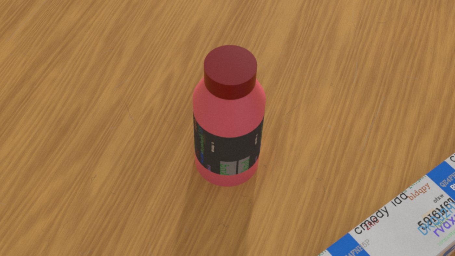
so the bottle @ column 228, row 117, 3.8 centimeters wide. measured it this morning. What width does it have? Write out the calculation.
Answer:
True size = 3.8 cm (given)
No estimate is needed, so the answer is 3.8 cm.
